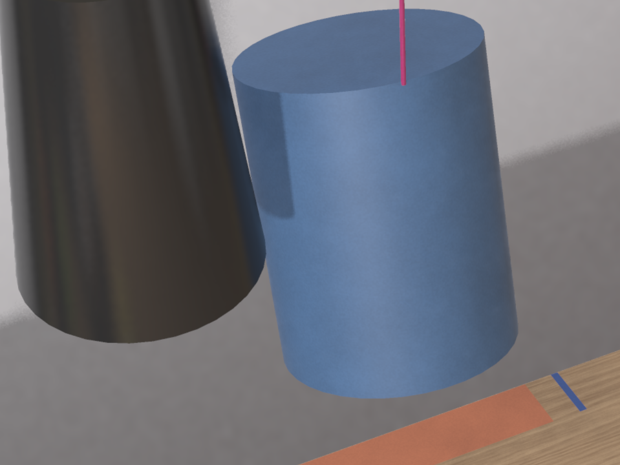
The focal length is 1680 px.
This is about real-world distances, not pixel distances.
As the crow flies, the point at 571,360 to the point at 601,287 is 7 centimetres.
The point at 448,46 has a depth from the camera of 51 centimetres.
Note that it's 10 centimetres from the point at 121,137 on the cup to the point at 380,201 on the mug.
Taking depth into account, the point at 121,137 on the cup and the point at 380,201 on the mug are 10 centimetres apart.
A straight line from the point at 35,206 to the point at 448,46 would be 14 centimetres long.
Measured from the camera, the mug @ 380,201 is 48 centimetres away.
